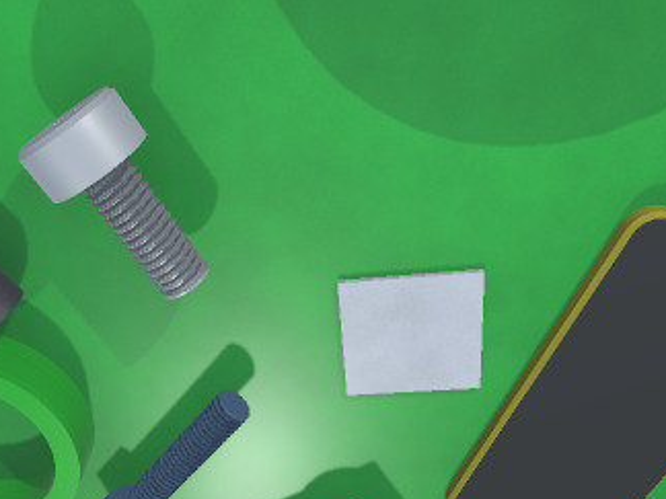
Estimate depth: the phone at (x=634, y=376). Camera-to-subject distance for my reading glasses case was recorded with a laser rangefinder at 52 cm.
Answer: Somewhere near 29.1 cm.
